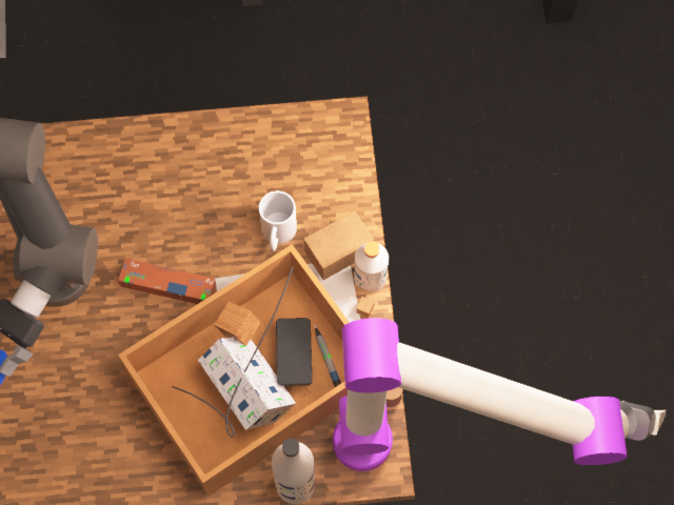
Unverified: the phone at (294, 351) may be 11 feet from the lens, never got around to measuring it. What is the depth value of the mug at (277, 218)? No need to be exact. roughly 9 feet
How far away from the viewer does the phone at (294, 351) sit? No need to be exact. roughly 9 feet
